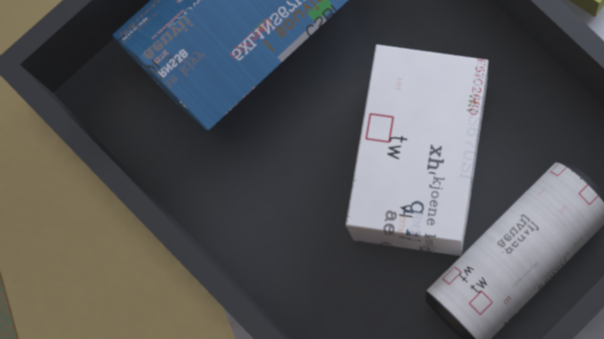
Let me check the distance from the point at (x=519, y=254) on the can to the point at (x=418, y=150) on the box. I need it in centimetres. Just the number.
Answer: 9.5
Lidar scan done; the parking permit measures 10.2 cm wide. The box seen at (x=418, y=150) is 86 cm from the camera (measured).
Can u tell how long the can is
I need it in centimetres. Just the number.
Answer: 13.5
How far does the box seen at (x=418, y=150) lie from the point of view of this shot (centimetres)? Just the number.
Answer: 86
